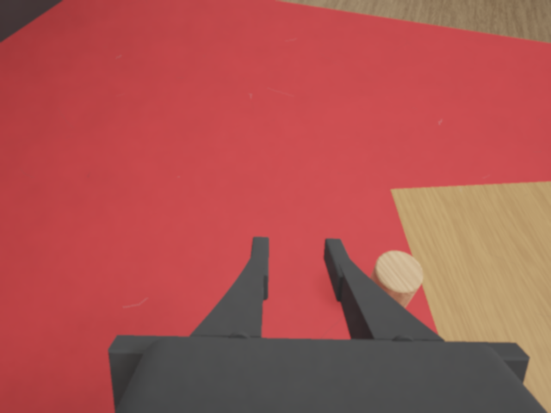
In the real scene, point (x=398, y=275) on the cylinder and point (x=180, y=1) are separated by 529 millimeters, point to point.
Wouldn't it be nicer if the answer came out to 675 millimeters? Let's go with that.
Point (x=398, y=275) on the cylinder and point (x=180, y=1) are 529 millimeters apart.
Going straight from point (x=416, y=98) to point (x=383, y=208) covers 169 millimeters.
